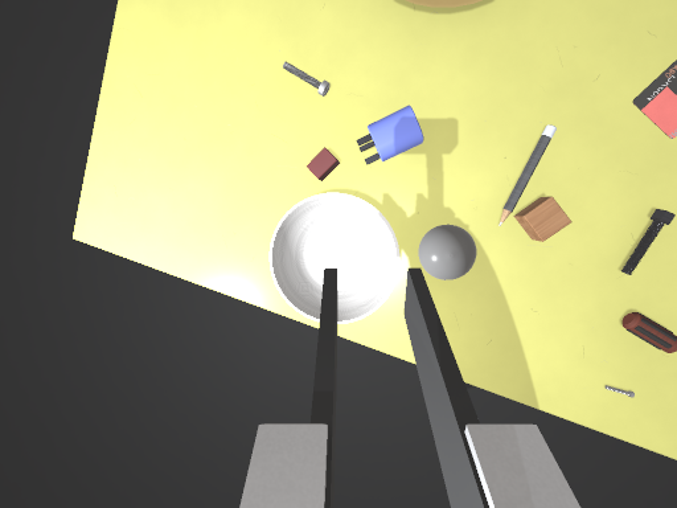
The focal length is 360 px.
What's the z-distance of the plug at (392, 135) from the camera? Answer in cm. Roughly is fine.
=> 35
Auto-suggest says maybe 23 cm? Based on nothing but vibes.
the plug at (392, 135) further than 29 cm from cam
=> yes
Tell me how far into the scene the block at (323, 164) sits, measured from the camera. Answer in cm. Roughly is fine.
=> 38
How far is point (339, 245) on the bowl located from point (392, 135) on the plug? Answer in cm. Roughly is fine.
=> 13
